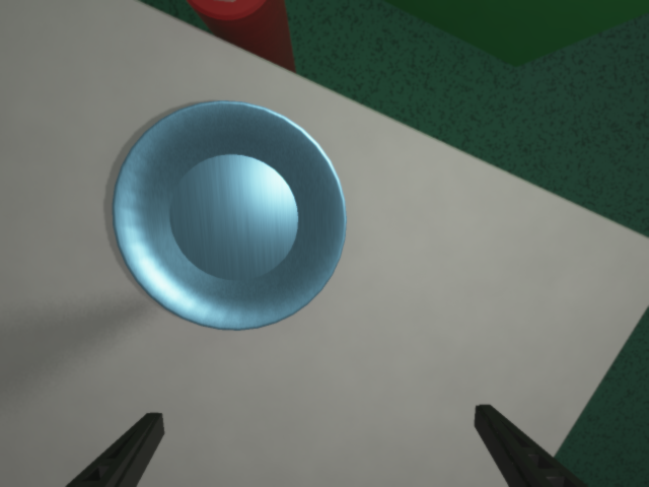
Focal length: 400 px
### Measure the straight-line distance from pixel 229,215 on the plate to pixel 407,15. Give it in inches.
35.1 inches or so.

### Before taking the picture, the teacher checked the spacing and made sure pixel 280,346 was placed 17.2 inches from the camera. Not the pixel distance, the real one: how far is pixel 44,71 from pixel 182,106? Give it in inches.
I get 5 inches.

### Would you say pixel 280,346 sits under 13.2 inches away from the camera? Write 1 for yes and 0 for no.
0

